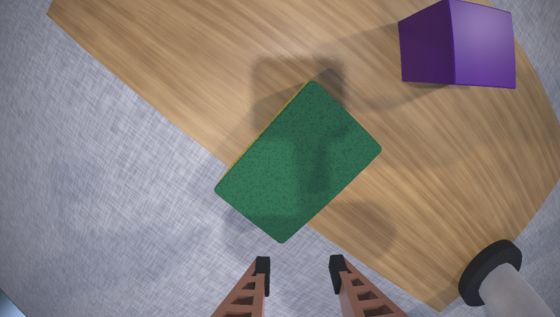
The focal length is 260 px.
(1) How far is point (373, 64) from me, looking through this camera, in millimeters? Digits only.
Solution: 175
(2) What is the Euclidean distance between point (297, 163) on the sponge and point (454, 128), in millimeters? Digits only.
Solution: 139
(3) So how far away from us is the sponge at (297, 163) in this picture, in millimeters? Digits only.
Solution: 159
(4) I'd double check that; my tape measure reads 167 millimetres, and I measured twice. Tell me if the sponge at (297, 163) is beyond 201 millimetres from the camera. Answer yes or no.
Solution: no
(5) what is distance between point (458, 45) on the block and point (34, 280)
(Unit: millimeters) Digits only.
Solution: 670
